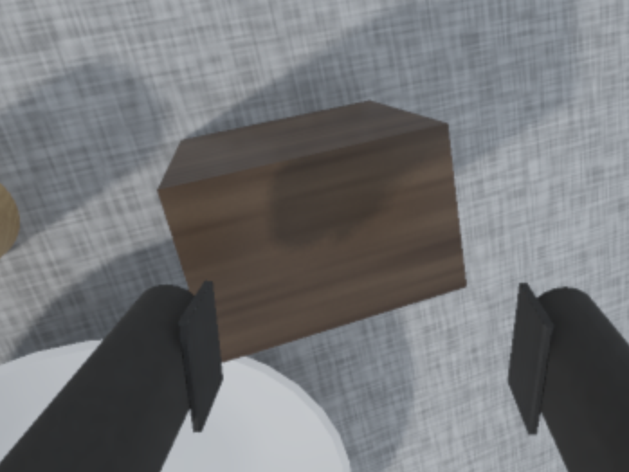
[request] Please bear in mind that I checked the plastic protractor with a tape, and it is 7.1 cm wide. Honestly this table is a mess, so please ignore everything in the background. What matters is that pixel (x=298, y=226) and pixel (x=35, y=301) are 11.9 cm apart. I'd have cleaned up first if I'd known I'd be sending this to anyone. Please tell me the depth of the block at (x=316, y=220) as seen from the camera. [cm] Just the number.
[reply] 12.1
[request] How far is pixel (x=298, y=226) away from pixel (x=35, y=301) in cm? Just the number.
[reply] 11.9
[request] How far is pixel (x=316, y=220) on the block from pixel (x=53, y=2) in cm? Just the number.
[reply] 11.3
